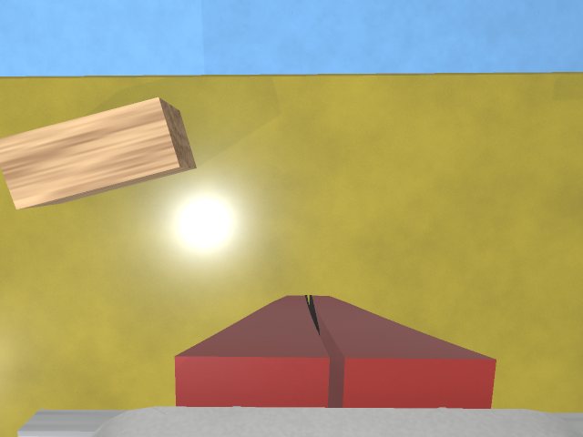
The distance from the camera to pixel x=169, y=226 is 9.5 inches.
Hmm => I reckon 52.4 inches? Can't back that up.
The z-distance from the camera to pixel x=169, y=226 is 9.5 inches.
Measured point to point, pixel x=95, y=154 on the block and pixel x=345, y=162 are 6.2 inches apart.
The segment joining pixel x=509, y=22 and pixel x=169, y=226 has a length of 38.4 inches.
